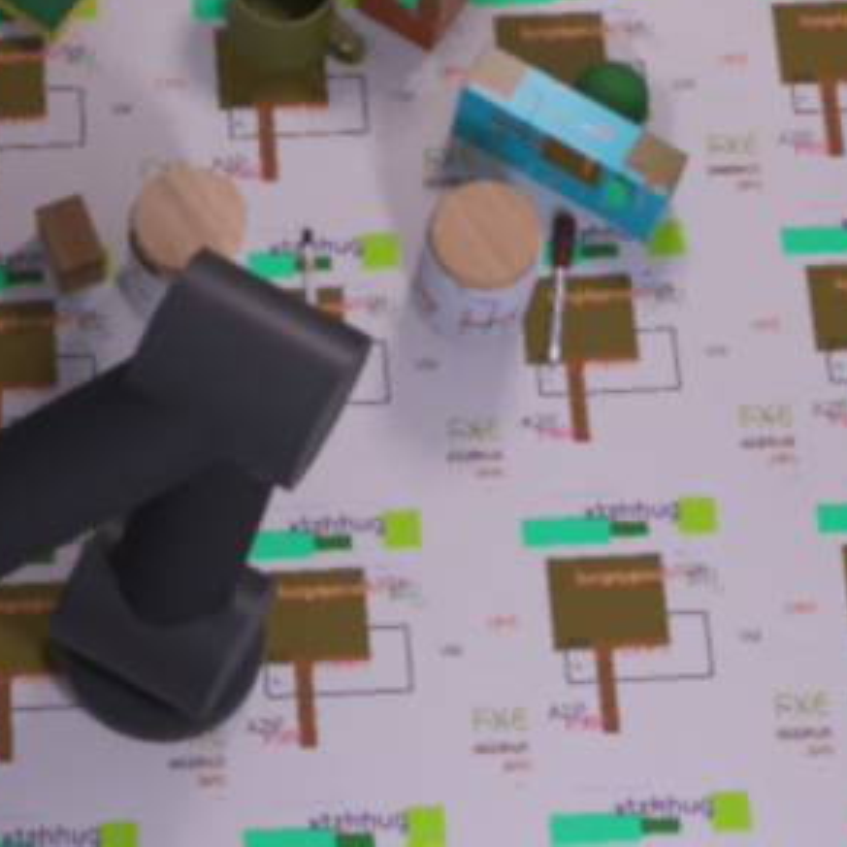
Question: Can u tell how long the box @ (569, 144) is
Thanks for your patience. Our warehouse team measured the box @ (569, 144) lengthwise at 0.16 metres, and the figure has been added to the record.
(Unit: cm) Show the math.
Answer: Real span ≈ 16.0 cm (given)
So the length is 16.0 cm.
